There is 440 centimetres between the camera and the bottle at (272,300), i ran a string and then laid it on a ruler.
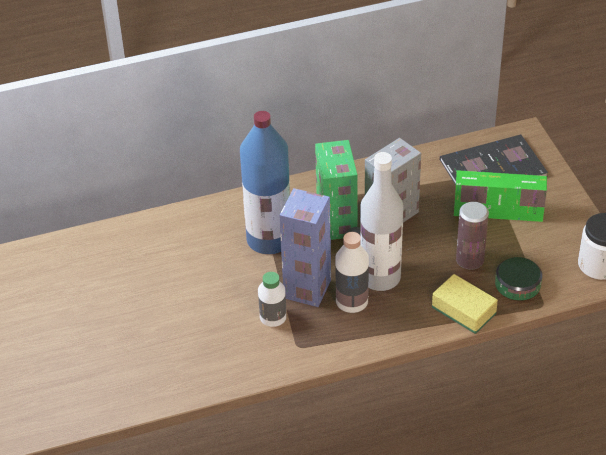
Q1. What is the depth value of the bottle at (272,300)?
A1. 440 centimetres

